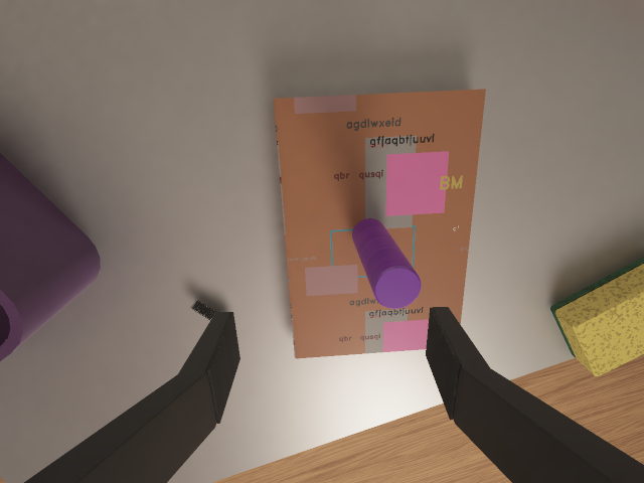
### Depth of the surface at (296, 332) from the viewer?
About 30.5 cm.

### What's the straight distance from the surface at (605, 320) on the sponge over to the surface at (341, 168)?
About 25.7 cm.

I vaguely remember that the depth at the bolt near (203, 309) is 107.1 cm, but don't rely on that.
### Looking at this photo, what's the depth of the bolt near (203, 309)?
About 30.5 cm.

